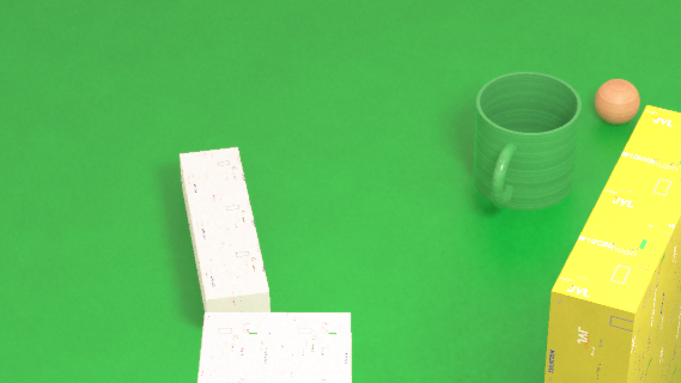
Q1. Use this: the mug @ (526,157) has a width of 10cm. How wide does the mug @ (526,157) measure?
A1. 10cm

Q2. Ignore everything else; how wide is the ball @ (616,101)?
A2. 4.4cm

